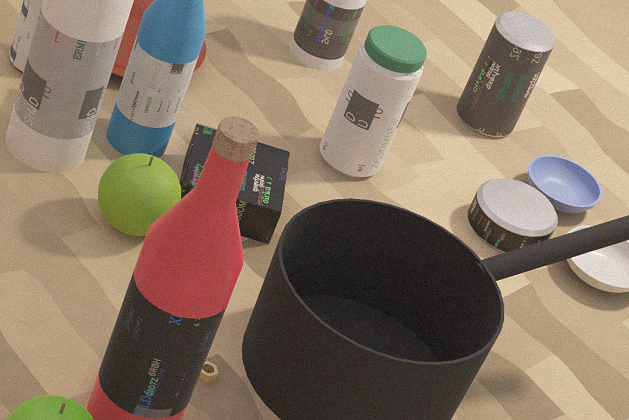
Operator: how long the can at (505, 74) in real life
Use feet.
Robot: 0.4
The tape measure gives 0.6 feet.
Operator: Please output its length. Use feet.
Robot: 0.6
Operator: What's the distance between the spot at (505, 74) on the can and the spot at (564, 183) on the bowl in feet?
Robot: 0.6
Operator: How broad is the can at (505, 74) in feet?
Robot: 0.3
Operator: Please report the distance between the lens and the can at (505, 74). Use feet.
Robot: 8.6
